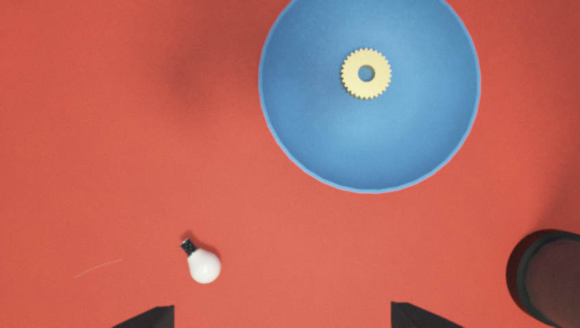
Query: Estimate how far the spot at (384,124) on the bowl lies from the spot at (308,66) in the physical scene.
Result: Taking depth into account, the spot at (384,124) on the bowl and the spot at (308,66) are 9.1 cm apart.
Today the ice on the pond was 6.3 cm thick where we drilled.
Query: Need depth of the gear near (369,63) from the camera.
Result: Measured from the camera, the gear near (369,63) is 34.9 cm away.
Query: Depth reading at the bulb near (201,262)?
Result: The bulb near (201,262) sits 32.9 cm from the camera.
